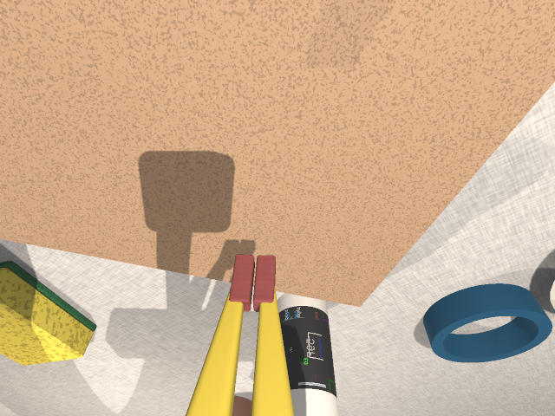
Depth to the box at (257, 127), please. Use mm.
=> 126 mm or so.
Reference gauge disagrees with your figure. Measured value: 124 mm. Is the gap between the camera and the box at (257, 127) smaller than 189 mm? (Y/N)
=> Y
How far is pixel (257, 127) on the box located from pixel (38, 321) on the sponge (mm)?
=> I get 266 mm.
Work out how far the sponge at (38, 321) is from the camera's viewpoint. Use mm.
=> 267 mm from the camera.
